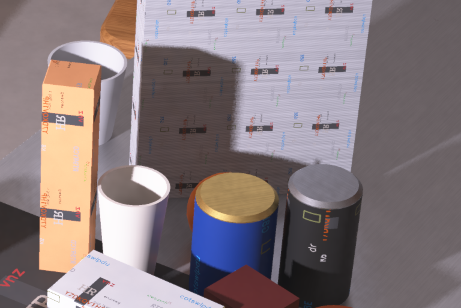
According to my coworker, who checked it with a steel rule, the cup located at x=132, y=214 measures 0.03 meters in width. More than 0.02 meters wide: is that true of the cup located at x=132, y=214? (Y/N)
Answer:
Y
